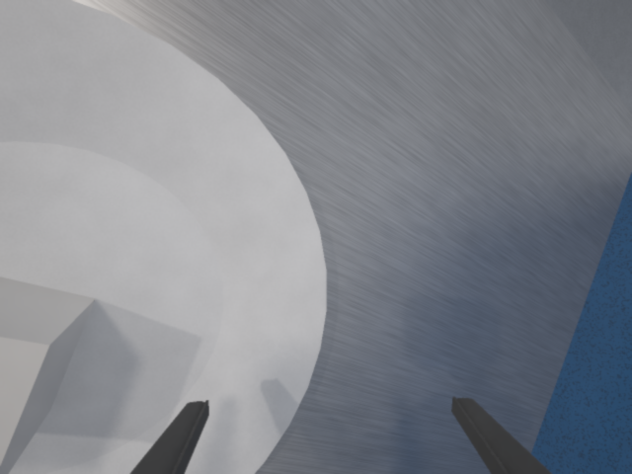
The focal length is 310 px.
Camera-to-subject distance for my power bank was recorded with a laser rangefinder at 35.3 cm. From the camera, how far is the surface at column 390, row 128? 21 cm
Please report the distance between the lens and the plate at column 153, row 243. 15.7 cm
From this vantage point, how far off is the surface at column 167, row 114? 14.7 cm
